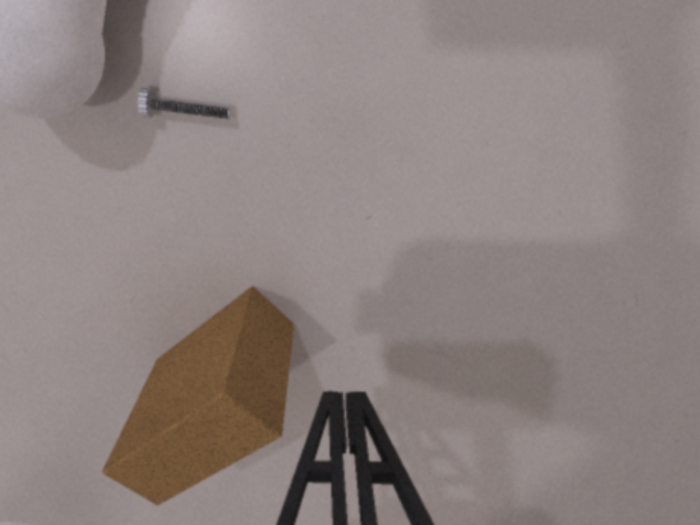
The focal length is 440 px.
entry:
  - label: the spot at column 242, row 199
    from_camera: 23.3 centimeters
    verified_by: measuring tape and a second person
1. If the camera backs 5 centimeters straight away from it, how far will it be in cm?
28.3 centimeters.
